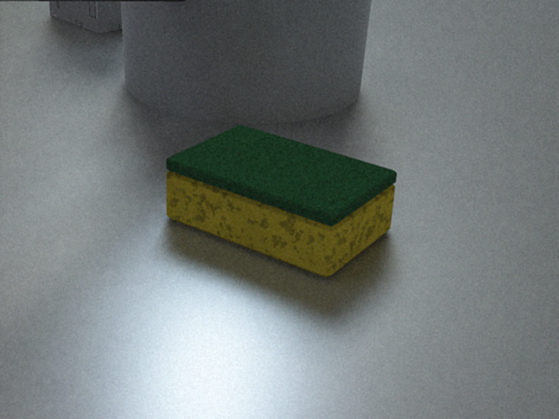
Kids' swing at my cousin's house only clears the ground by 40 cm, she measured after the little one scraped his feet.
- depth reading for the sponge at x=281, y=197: 38.3 cm
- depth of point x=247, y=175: 40.1 cm
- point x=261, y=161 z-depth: 41.7 cm
